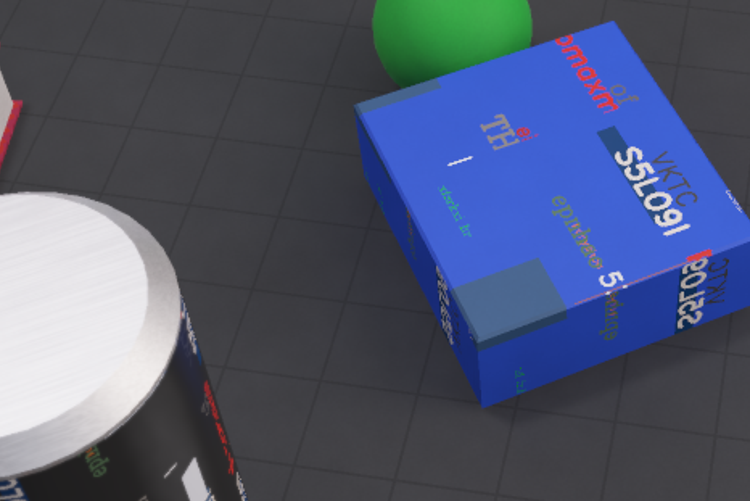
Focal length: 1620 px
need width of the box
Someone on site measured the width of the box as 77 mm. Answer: 77 mm.
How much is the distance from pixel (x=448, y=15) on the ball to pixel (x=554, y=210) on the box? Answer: About 64 mm.
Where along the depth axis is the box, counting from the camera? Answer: About 388 mm.
